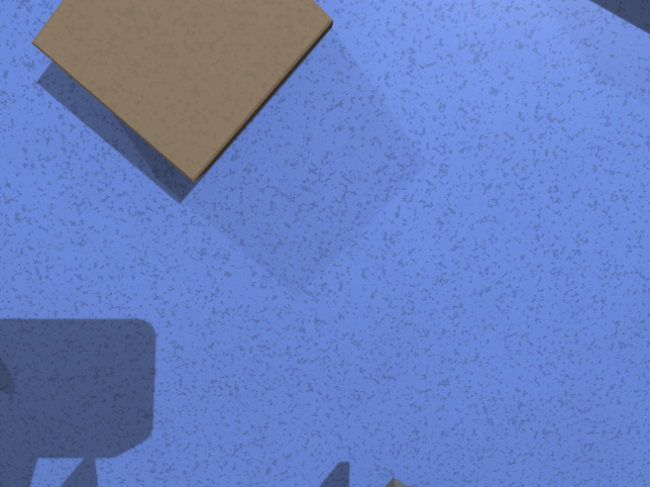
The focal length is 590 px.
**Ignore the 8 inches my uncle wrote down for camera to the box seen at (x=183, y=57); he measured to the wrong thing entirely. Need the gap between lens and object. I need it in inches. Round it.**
7

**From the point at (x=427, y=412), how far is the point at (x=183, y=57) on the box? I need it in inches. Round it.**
6

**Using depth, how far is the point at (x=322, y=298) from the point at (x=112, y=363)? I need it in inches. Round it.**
3

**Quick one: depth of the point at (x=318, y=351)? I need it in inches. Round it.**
9

